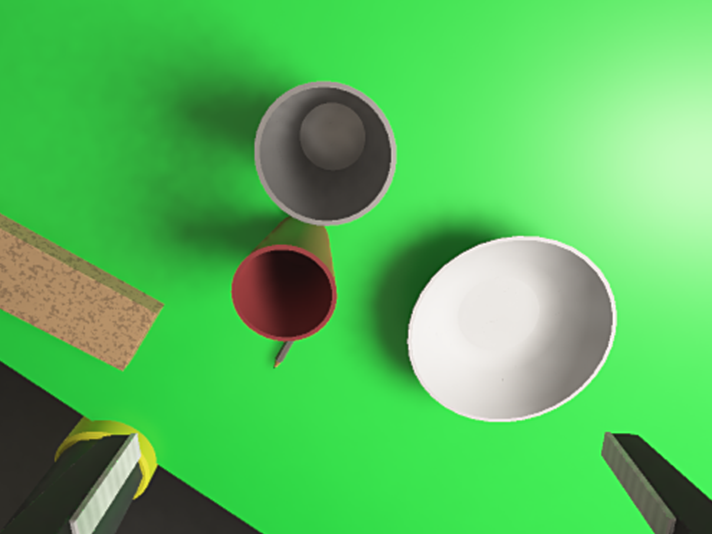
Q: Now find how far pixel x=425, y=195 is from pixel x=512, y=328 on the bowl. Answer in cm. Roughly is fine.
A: 15 cm
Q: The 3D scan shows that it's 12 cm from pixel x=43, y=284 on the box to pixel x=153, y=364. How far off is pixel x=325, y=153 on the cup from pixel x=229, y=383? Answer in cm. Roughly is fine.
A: 25 cm
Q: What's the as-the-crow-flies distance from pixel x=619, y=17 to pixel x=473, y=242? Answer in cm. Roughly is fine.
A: 21 cm
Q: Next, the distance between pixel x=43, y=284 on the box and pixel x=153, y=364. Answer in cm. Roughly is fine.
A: 12 cm
